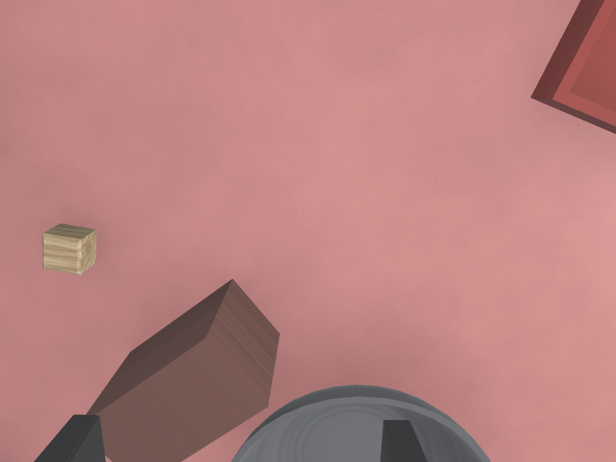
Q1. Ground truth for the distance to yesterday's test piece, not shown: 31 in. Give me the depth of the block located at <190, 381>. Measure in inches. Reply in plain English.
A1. Roughly 7.1 in from the viewpoint.

